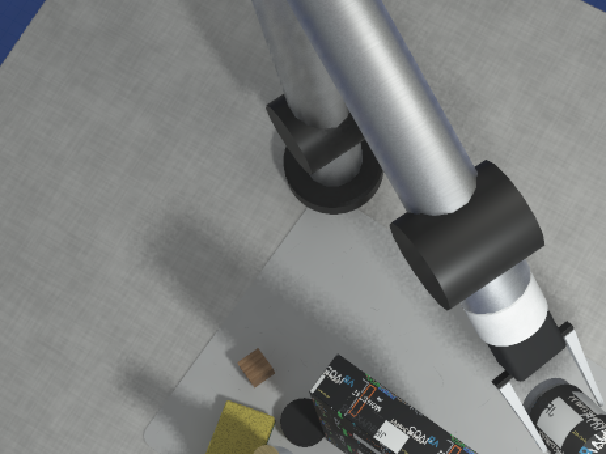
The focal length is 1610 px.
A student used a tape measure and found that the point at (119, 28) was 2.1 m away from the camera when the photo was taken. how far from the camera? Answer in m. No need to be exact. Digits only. 2.1
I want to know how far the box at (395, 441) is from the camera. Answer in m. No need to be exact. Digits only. 1.6
